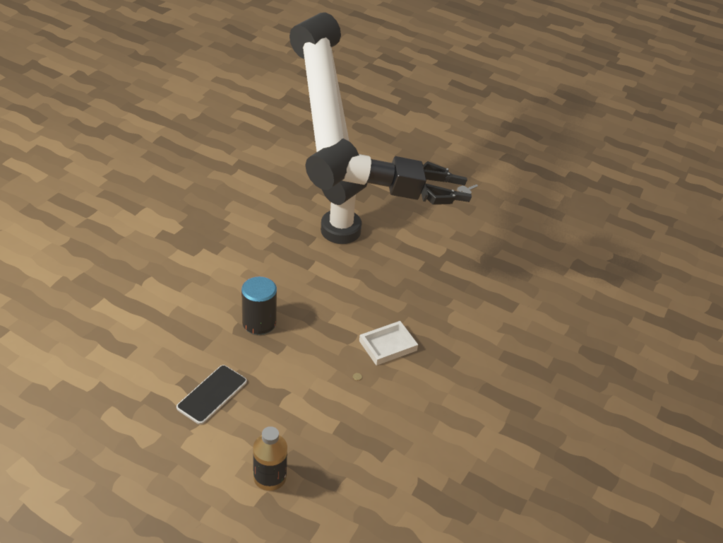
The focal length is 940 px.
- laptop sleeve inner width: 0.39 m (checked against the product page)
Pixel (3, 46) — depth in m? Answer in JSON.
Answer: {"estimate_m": 2.78}
